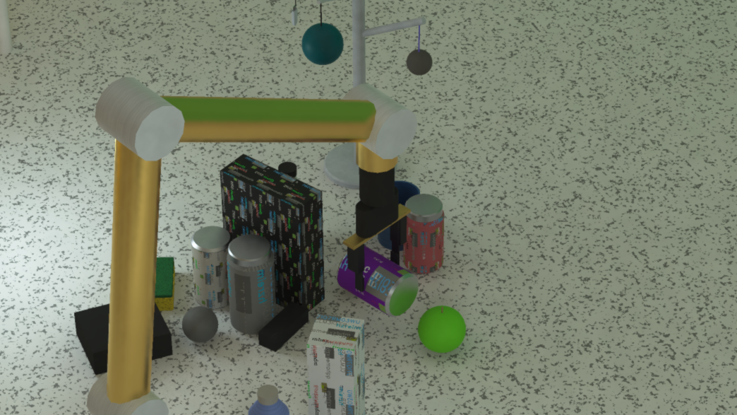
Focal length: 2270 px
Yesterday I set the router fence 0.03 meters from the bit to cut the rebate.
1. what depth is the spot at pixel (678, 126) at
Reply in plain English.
That's 4 meters.
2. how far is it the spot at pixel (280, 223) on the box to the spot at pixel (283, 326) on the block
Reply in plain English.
approx 0.16 meters
